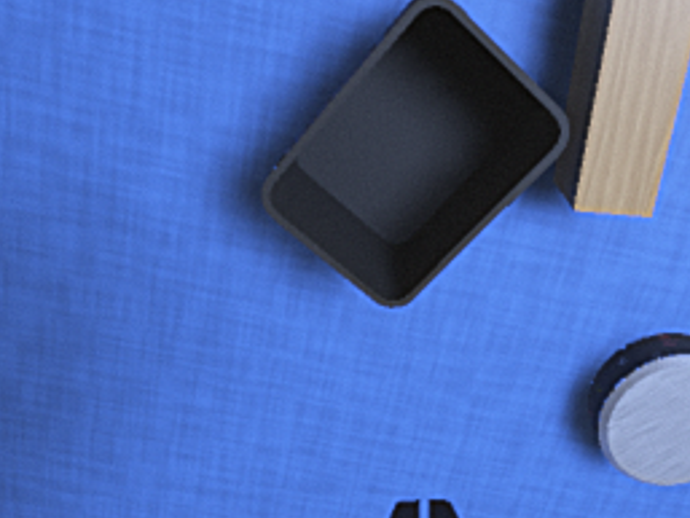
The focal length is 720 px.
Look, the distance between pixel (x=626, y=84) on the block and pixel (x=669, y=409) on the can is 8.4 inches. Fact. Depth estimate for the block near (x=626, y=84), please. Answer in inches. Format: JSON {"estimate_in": 14.1}
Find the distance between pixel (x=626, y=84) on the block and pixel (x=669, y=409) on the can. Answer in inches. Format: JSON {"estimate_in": 8.4}
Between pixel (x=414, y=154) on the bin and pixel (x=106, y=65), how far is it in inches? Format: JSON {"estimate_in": 7.3}
